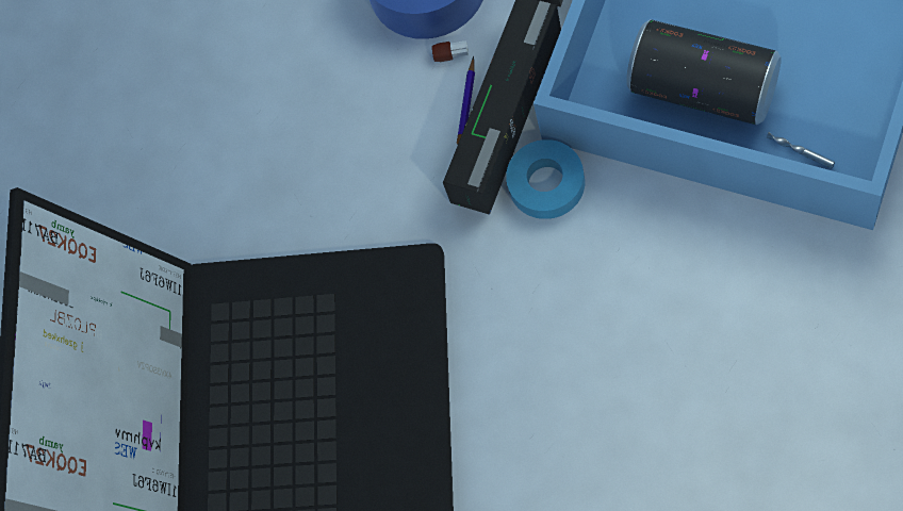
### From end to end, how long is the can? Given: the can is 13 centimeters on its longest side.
13 centimeters

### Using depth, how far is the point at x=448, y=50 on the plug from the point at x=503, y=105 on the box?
10 centimeters

